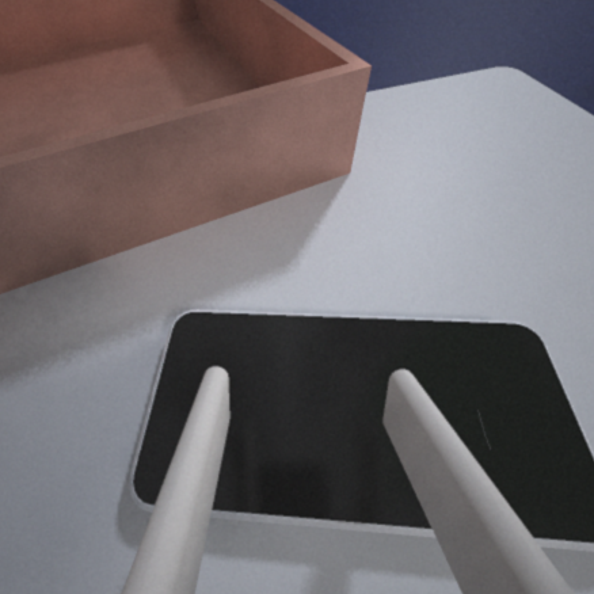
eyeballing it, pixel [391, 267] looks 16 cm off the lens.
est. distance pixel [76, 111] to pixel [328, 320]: 25.6 cm
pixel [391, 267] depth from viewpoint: 15.1 cm
